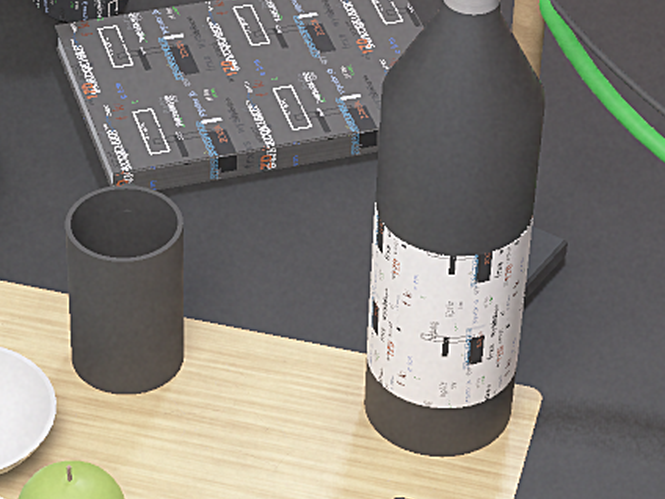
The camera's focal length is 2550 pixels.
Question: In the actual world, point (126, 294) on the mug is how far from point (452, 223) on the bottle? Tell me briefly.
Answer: Roughly 0.7 ft in a straight line.

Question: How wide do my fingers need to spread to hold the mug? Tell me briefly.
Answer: 0.2 ft, roughly.

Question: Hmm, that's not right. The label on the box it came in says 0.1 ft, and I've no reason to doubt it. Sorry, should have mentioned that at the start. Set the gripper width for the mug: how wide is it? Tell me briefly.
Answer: I'll go with the given 0.1 ft.

